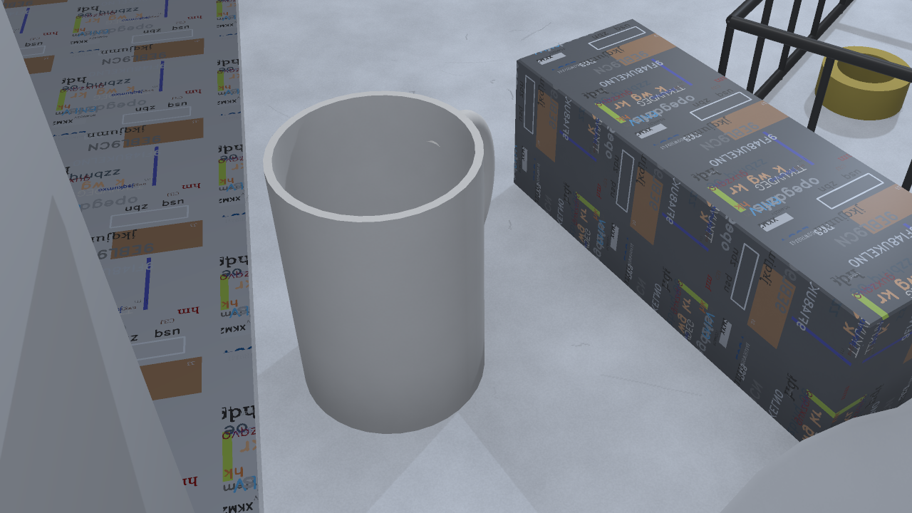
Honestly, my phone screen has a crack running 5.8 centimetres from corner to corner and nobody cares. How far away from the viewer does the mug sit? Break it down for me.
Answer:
Real span ≈ 7.3 cm
Endpoints: (285, 281), (484, 242)
Span in the image = √((484 - 285)² + (281 - 242)²) = 203 px
Focal length ≈ 940 px
Depth = focal length · real span / span in the image = 940 · 7.3 / 203 = 33.8 cm
